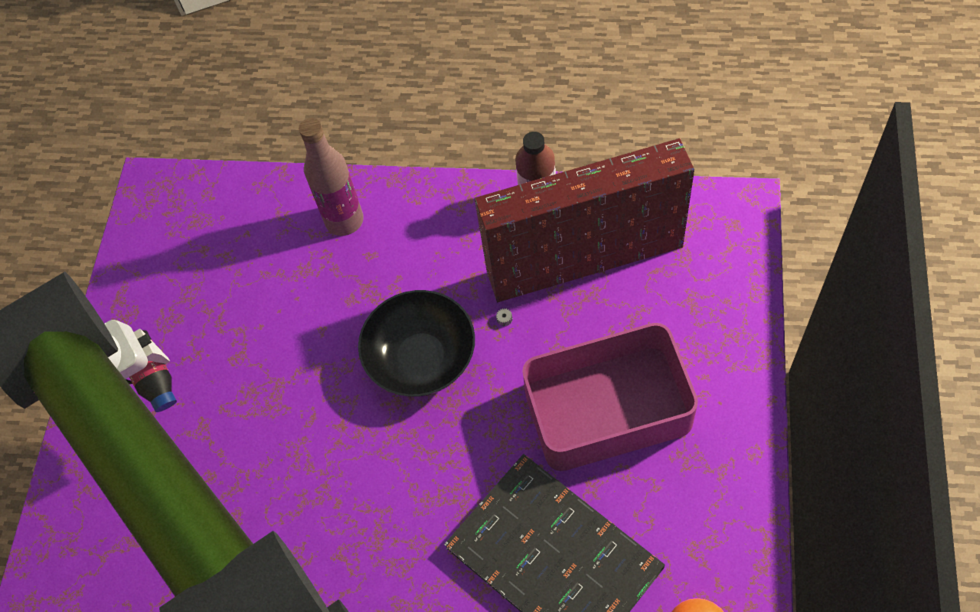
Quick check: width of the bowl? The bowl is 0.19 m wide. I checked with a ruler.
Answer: 0.19 m
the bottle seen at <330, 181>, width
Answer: 0.07 m
